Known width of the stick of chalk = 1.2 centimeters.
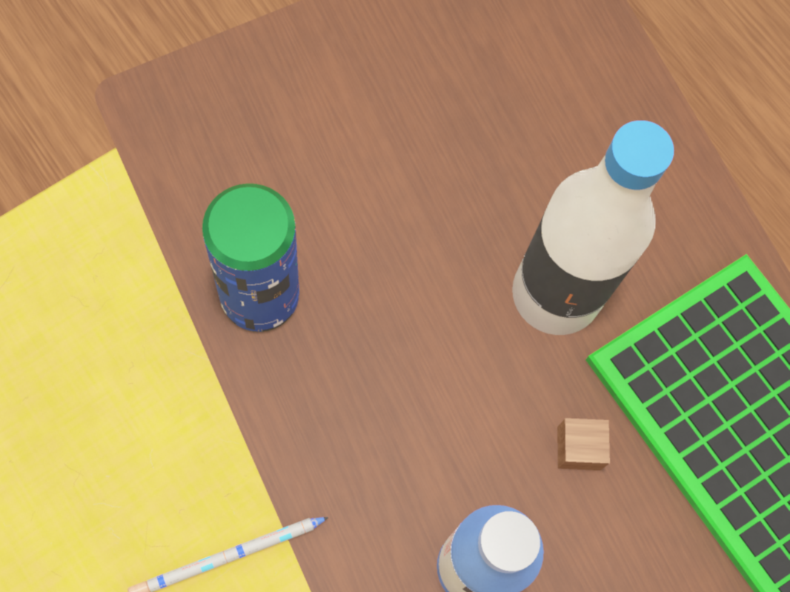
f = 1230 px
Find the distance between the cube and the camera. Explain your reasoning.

Physical span ≈ 3.1 cm
Opposite edges: (557, 444), (608, 444)
Span in pixels = 608 − 557 = 51 px
Distance = focal length × physical span ÷ span in pixels = 1230 × 3.1 ÷ 51 = 74.8 cm
